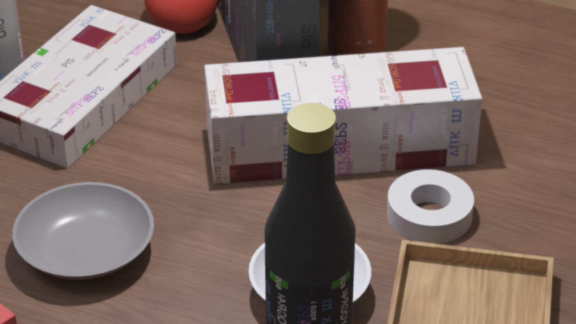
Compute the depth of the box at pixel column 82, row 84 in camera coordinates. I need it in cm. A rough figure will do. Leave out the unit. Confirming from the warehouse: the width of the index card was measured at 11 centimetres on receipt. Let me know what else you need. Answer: 129
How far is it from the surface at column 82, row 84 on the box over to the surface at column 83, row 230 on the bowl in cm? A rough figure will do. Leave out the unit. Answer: 15
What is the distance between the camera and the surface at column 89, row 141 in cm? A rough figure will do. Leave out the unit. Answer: 128
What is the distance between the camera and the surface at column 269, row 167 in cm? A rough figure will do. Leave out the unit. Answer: 124
